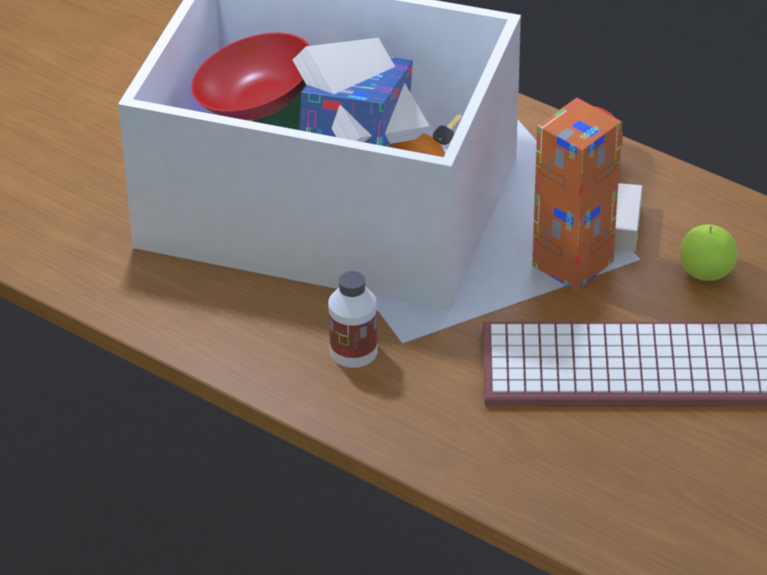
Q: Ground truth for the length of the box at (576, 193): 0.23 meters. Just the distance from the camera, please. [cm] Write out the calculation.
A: Actual span = 23.0 cm (given)
Edge pixels: (569, 287), (581, 100)
Span in pixels = sqrt((581 - 569)**2 + (287 - 100)**2) = 187 px
Focal length ~ 2620 px
Distance = focal length * actual span / span in pixels = 2620 * 23.0 / 187 = 322.2 cm
